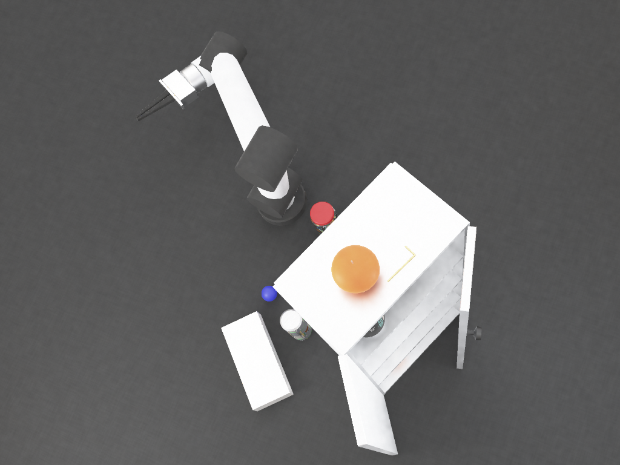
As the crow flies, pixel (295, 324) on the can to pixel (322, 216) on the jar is 270 millimetres.
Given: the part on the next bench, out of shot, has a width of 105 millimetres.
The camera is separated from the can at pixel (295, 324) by 1670 millimetres.
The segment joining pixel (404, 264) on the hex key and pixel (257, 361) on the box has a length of 736 millimetres.
